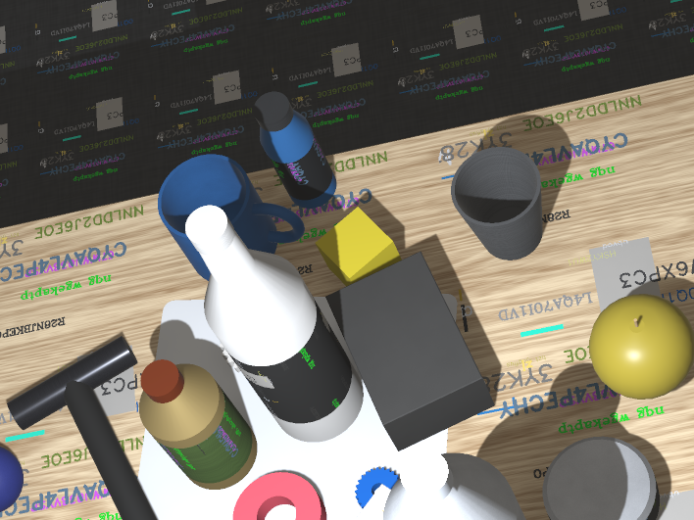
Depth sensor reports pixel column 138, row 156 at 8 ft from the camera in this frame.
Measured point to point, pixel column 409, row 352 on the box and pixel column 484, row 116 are 3.5 ft apart.
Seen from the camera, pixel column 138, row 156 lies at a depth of 8 ft.
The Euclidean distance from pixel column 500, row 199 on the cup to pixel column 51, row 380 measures 1.1 ft.
